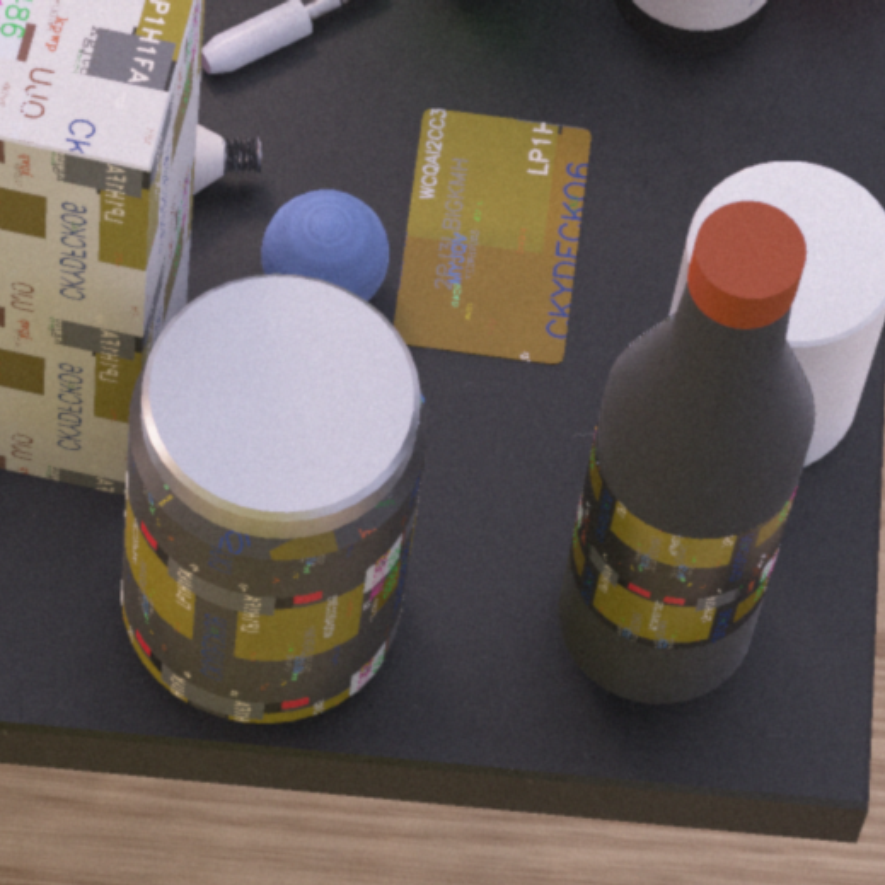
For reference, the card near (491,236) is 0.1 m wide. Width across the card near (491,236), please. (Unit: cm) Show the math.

Real span ≈ 10.0 cm (given)
There's nothing to calculate: the width is 10.0 cm.
